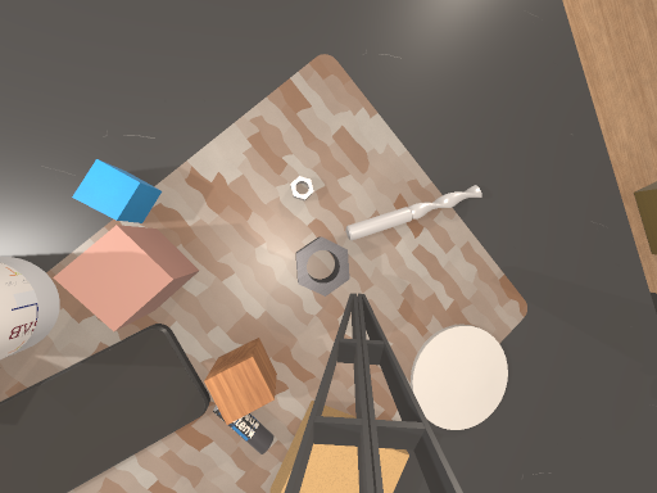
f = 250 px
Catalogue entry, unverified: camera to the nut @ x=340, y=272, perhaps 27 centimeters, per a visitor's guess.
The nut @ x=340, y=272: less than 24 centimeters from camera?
yes
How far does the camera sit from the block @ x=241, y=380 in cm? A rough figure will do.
about 16 centimeters
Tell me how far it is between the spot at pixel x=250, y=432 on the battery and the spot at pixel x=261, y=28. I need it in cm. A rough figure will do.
about 31 centimeters
